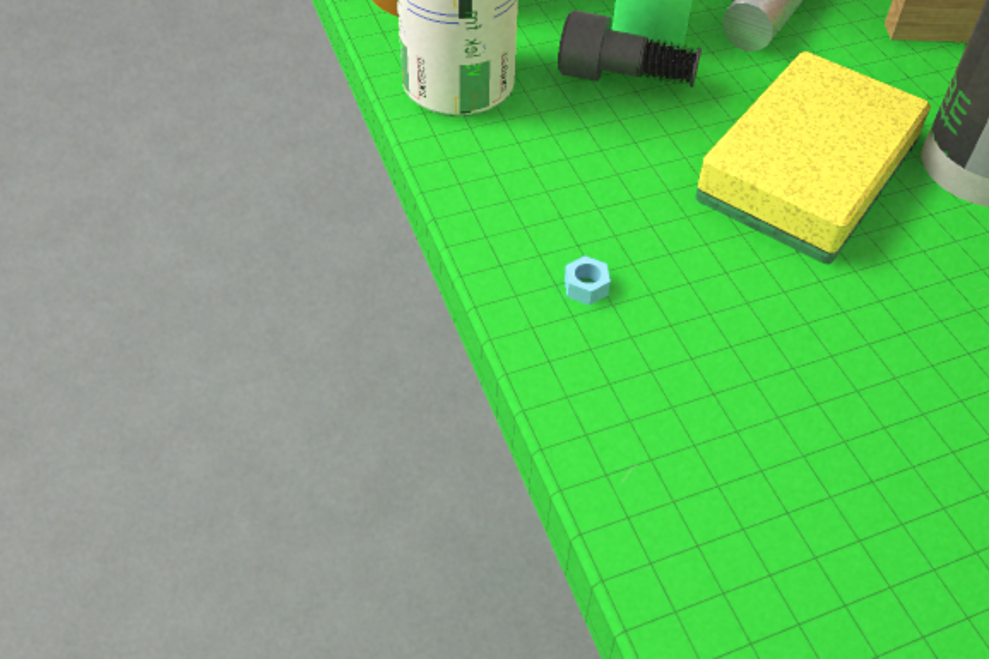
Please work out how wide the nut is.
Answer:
Approximately 1.7 cm.
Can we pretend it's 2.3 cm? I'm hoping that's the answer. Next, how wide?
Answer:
Approximately 1.7 cm.
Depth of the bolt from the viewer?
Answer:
Approximately 47.2 cm.
